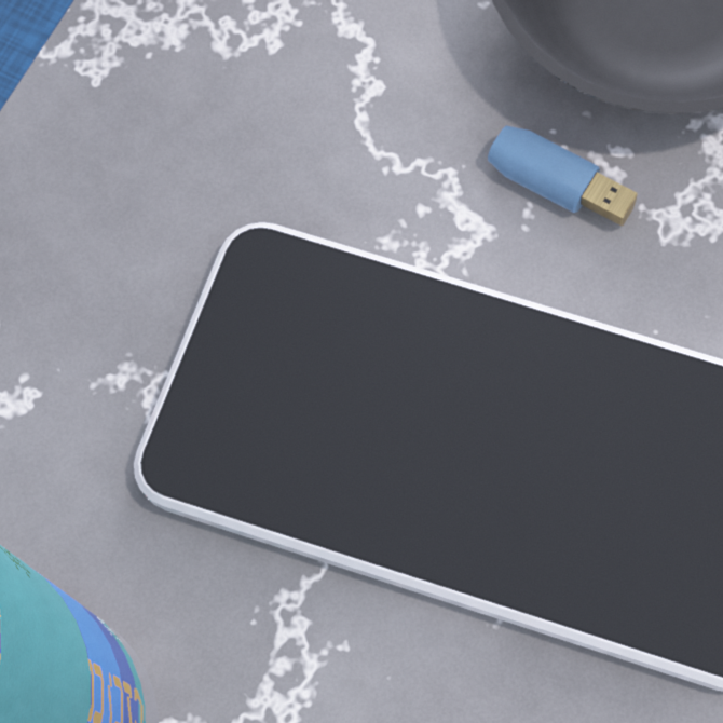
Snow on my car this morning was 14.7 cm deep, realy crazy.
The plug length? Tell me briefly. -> around 3.9 cm
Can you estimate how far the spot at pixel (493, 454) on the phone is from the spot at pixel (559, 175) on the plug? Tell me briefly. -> Approximately 7.5 cm.
